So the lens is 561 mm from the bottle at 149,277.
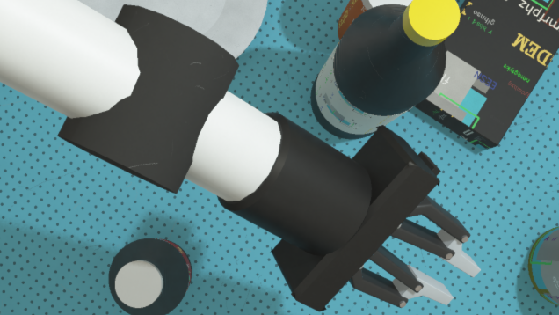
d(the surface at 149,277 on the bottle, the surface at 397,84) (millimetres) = 211
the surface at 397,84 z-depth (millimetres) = 603
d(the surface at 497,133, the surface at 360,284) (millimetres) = 283
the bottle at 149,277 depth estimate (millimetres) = 561
